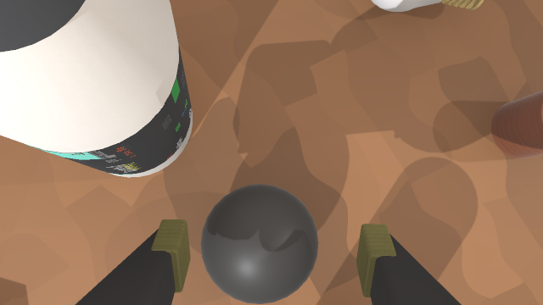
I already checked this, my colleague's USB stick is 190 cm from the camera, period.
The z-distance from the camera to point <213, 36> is 19.2 cm.
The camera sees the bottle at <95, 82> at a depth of 7.9 cm.
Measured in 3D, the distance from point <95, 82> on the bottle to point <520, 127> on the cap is 17.2 cm.
